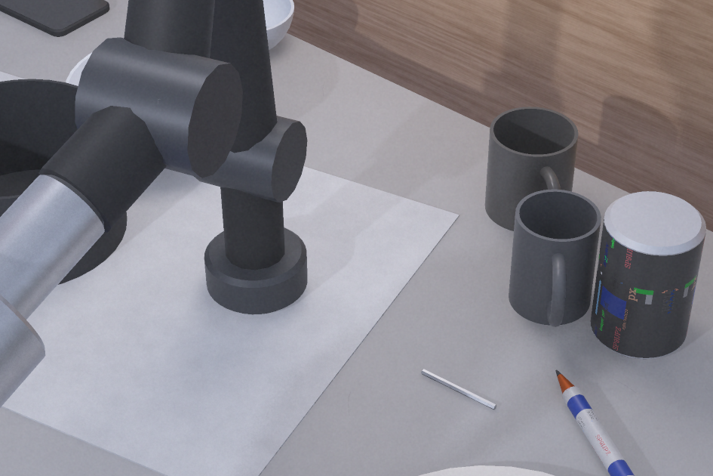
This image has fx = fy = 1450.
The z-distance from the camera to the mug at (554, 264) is 107.5 centimetres.
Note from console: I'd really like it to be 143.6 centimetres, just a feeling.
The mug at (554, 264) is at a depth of 107.5 centimetres.
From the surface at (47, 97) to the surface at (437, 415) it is 44.8 centimetres.
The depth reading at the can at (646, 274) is 104.4 centimetres.
